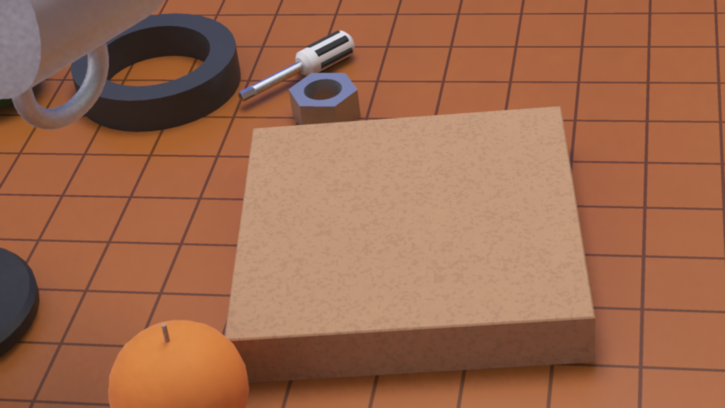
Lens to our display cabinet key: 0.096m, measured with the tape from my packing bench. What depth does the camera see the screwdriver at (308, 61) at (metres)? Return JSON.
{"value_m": 0.977}
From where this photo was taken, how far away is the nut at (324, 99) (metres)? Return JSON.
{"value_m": 0.927}
